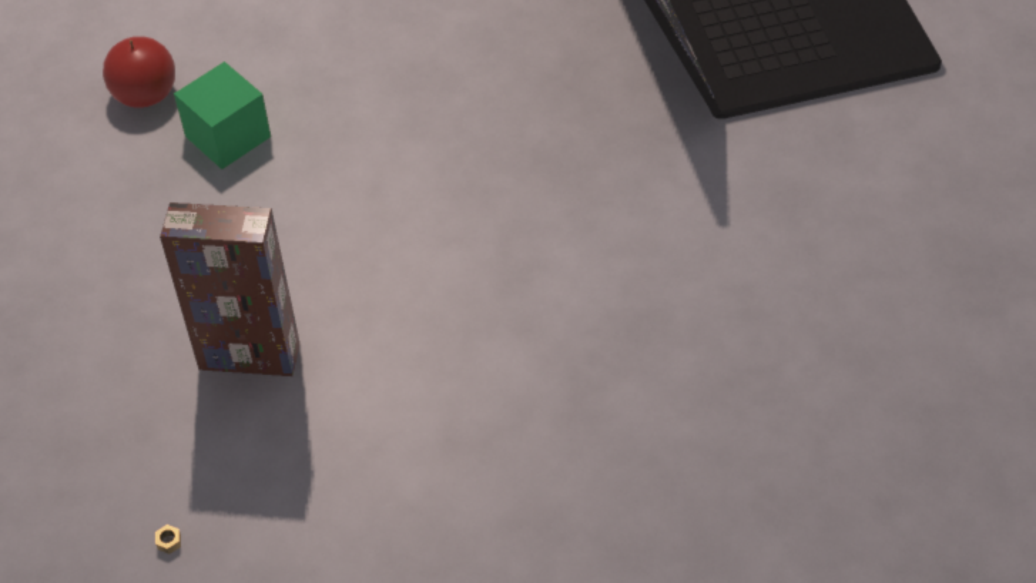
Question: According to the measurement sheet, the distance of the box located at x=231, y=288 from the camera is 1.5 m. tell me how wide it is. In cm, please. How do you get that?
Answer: Depth = 150.0 cm (as stated)
Edges: (179, 300), (285, 278)
Size in pixels = √((285 - 179)² + (300 - 278)²) = 108 px
Focal length ≈ 1790 px
Real size = depth × size in pixels / focal length = 150.0 × 108 / 1790 = 9.1 cm
